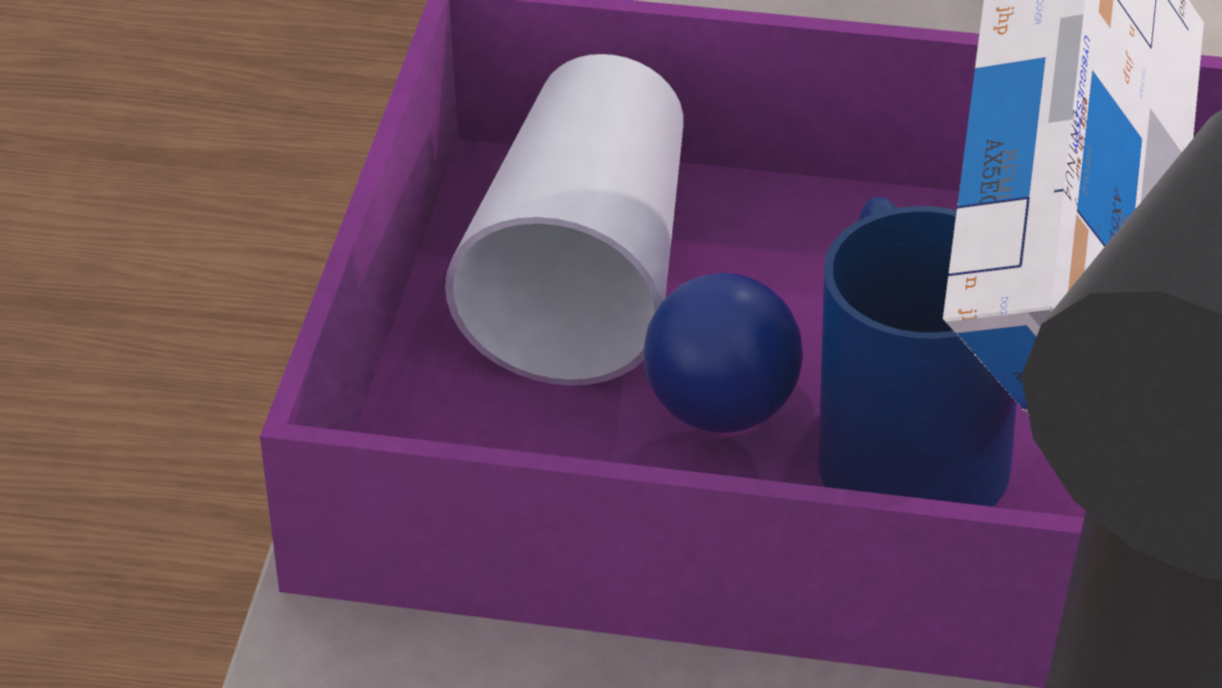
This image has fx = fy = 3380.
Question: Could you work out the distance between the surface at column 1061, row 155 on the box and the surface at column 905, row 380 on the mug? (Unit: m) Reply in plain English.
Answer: The direct distance between the surface at column 1061, row 155 on the box and the surface at column 905, row 380 on the mug works out to 0.099 m.

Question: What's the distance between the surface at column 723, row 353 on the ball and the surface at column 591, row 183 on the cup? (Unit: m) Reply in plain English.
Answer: The direct distance between the surface at column 723, row 353 on the ball and the surface at column 591, row 183 on the cup works out to 0.086 m.

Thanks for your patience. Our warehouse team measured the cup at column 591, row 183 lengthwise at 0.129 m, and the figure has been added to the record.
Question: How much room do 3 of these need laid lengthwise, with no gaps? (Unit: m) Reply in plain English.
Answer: It works out to 0.387 m.

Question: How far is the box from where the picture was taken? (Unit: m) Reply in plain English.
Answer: The camera sees the box at a depth of 1.087 m.

